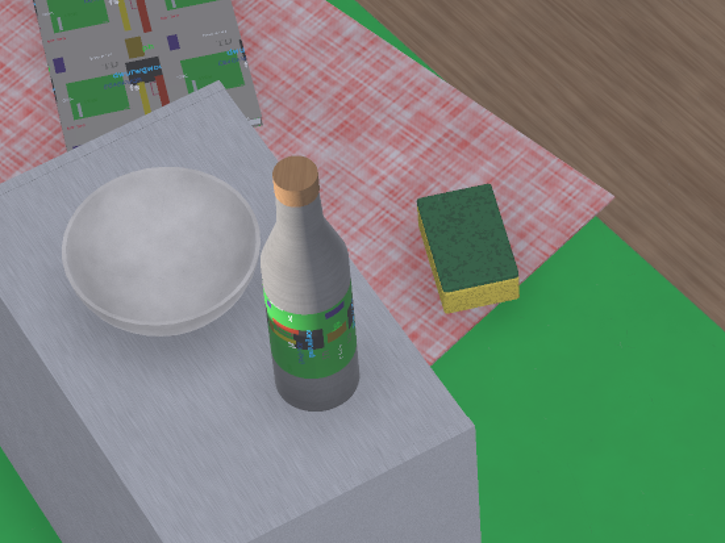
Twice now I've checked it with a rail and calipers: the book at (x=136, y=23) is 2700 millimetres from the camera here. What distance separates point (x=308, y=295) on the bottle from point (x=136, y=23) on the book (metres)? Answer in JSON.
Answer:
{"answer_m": 0.62}
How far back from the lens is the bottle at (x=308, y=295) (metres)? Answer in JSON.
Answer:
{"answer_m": 2.12}
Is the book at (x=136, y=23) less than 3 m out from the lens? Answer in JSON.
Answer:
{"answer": true}
